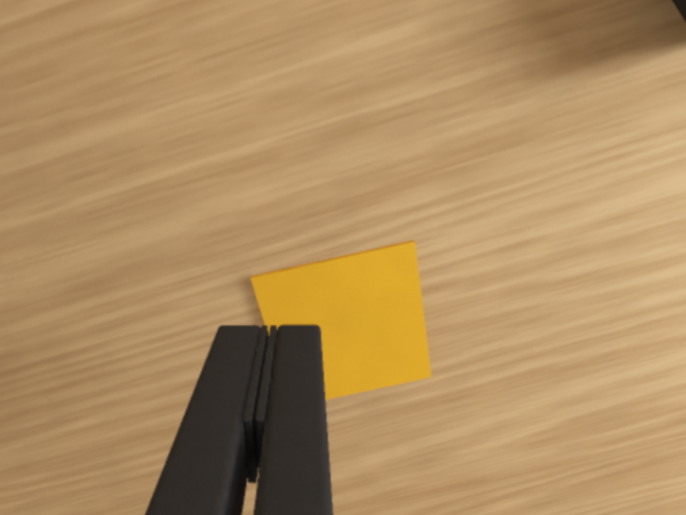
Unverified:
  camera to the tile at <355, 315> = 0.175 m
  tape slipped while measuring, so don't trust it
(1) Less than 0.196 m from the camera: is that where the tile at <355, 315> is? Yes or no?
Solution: yes
